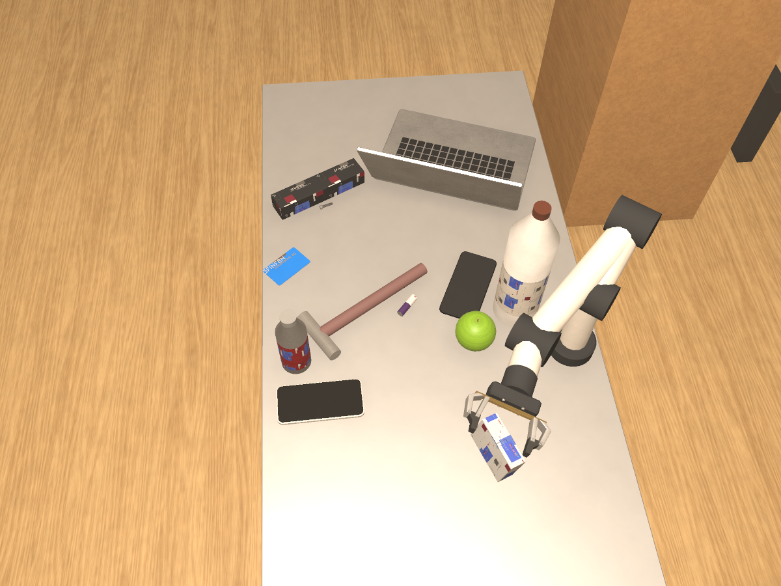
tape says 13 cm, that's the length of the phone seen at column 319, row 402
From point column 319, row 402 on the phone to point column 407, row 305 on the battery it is 22 cm.
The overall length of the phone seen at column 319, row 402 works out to 13 cm.
